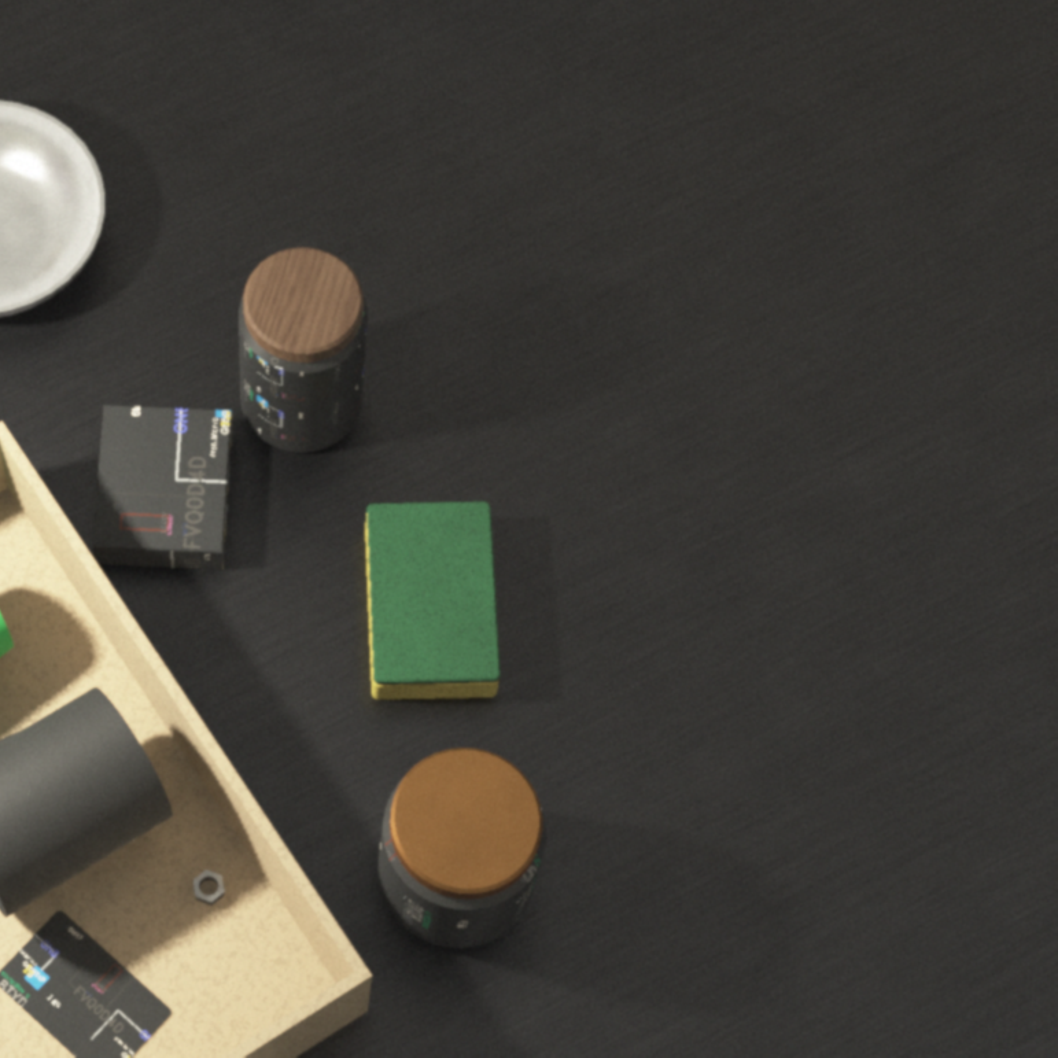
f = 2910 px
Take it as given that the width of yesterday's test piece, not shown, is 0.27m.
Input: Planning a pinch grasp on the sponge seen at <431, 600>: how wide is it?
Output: 0.07m
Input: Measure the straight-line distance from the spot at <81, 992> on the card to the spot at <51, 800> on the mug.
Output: 0.12m
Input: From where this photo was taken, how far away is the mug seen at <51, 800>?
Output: 1.54m
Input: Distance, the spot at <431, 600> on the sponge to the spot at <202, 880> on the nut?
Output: 0.2m
